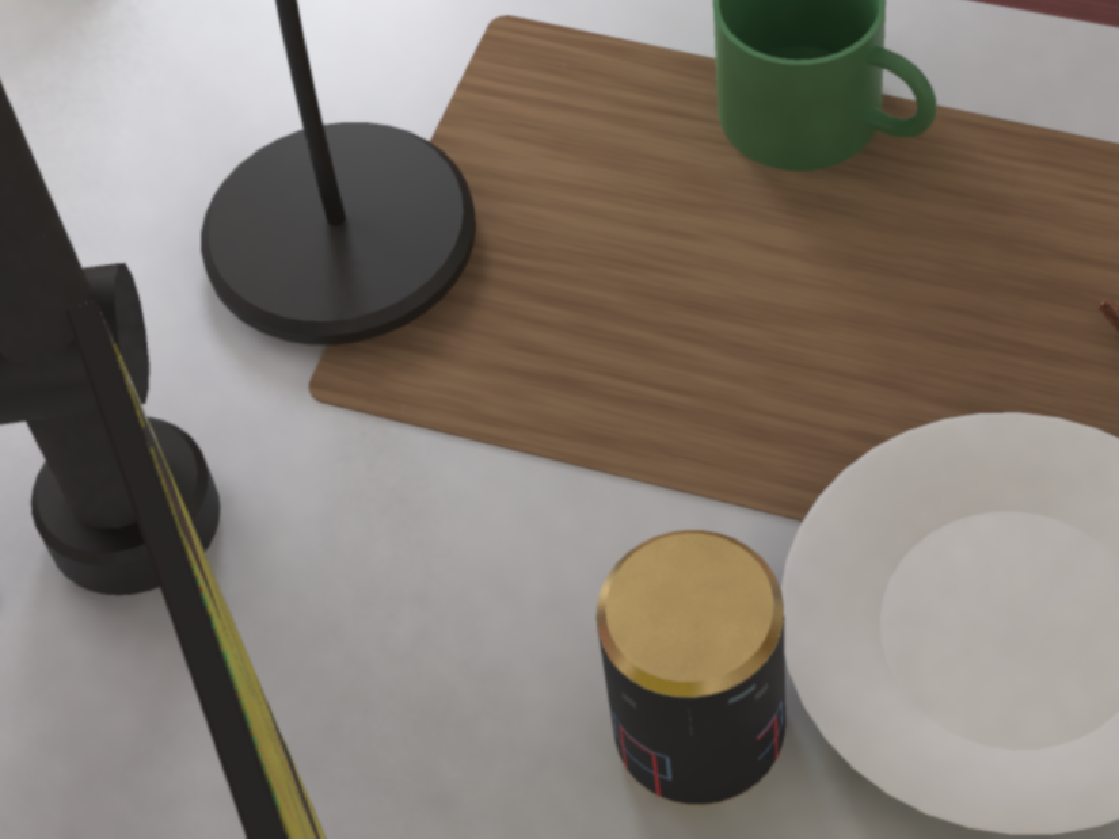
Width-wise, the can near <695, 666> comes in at 7.1 cm.
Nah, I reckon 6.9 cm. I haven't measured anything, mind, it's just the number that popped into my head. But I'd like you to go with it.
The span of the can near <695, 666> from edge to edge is 7.1 cm.
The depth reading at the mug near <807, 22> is 118.4 cm.
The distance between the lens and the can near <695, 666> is 86.7 cm.
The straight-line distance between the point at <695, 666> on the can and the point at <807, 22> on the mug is 43.1 cm.
